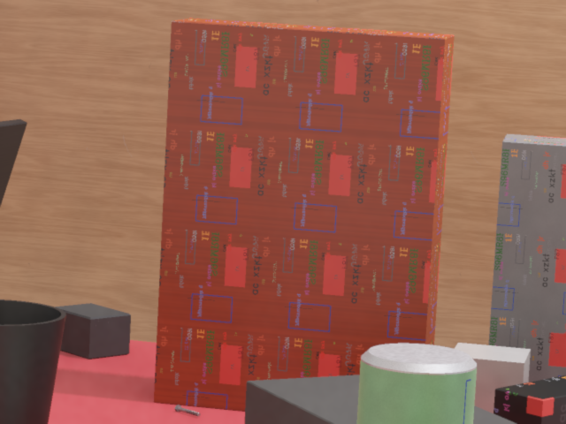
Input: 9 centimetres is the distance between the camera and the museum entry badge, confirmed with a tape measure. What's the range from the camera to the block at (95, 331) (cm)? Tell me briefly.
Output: 174 centimetres, roughly.
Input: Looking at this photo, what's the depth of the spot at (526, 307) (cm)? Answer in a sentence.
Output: It's roughly 163 centimetres from the lens.
